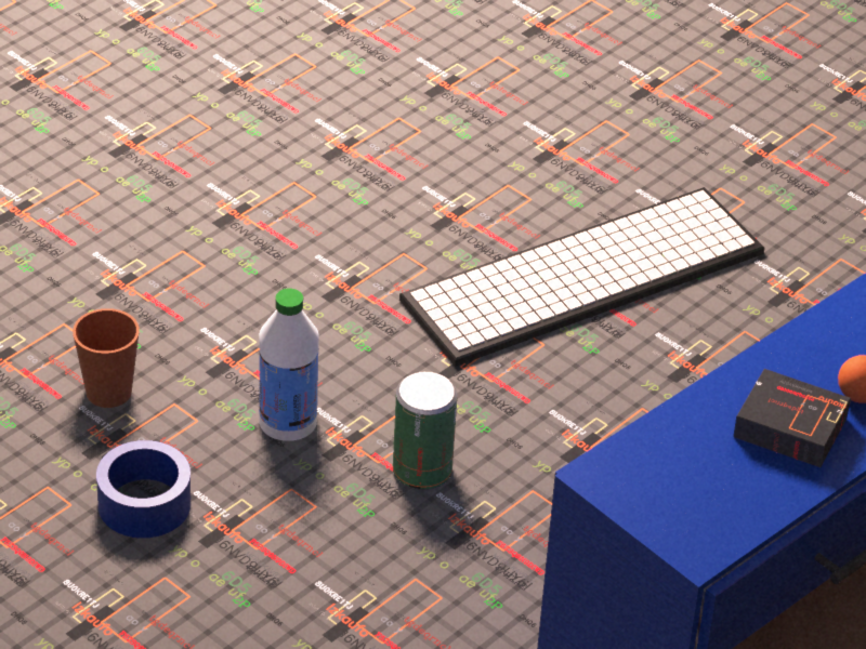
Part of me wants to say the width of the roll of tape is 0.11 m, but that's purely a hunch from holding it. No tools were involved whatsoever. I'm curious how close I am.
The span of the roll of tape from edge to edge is 0.1 m.
